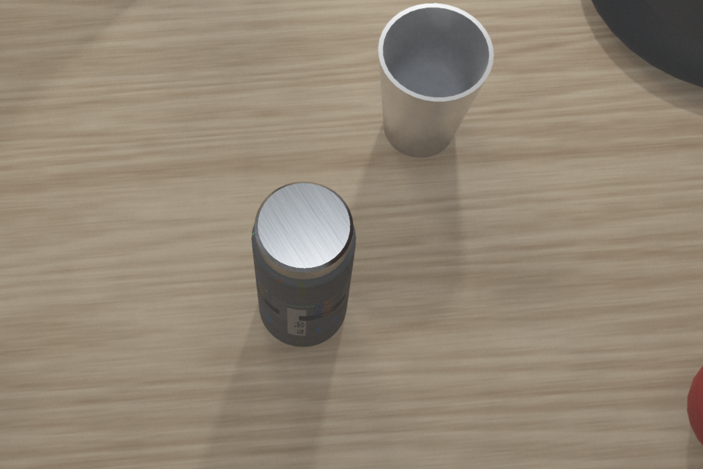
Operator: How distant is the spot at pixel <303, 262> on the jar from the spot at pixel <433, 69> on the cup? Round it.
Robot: about 24 centimetres
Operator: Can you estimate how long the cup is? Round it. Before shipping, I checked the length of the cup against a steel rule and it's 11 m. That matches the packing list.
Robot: About 11 centimetres, going by the photo. Is 11 m a typo?
